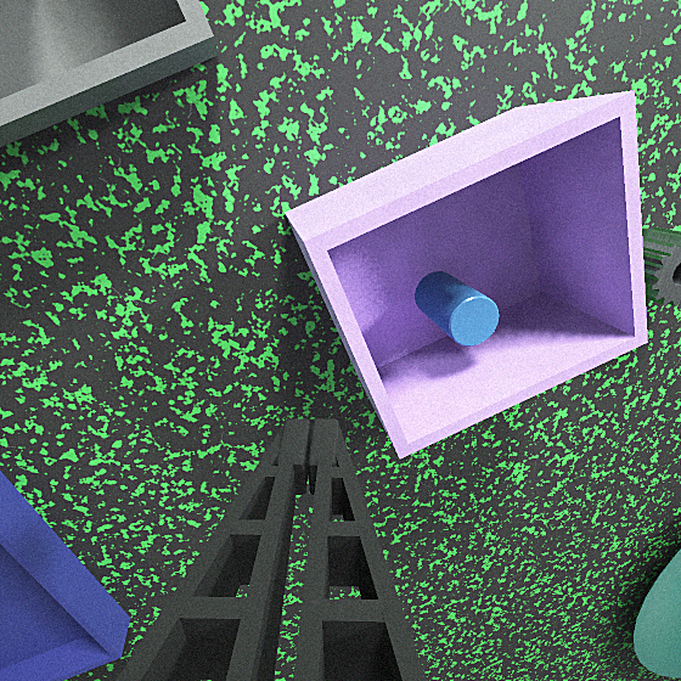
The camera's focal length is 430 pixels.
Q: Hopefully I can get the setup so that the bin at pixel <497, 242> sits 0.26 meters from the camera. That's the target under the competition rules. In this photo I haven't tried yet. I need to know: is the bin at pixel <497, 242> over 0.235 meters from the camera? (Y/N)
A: N
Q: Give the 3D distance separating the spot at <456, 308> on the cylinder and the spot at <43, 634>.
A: 0.265 meters
